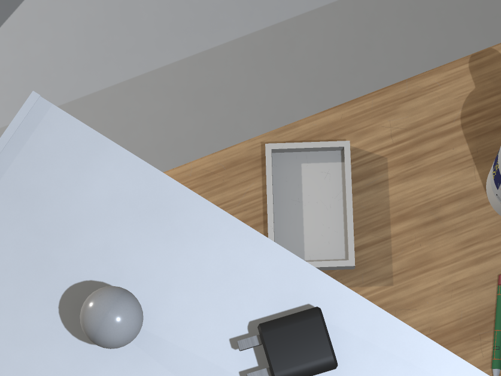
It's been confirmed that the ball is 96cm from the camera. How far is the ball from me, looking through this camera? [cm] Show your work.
Distance = 96.0 cm (your figure)
Answer: 96.0 cm
